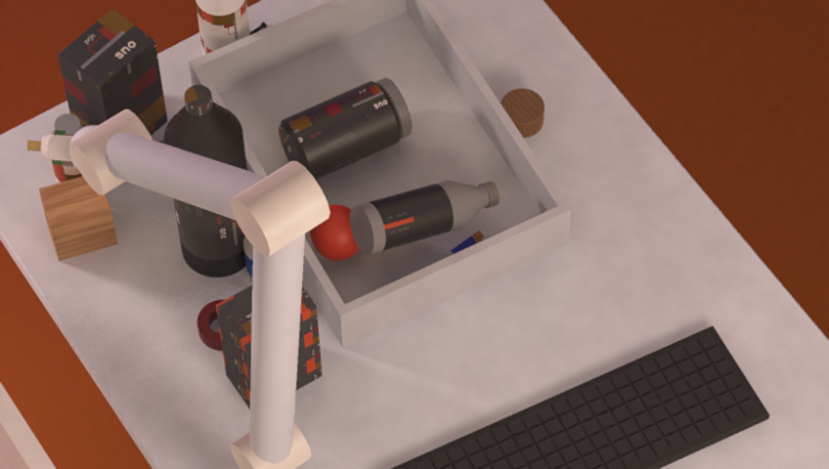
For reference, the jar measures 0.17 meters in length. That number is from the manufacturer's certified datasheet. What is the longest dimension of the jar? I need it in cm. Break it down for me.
Physical size = 17.0 cm (given)
Answer: 17.0 cm
